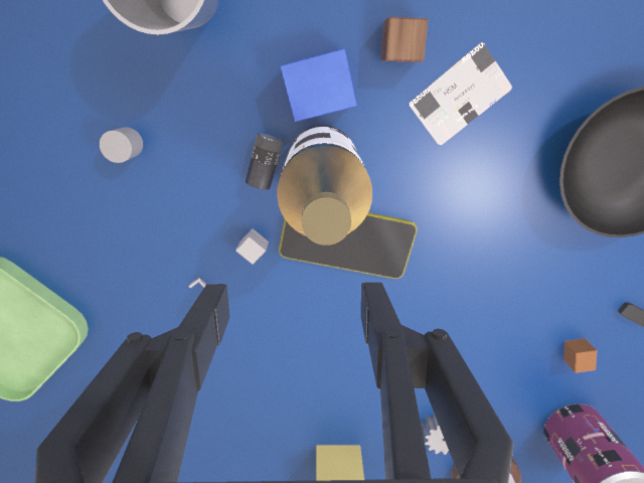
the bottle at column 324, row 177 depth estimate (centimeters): 28.2
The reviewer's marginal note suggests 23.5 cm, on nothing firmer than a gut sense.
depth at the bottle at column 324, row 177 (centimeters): 28.2
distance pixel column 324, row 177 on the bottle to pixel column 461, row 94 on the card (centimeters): 21.8
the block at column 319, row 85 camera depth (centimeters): 37.9
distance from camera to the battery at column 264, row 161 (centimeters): 41.7
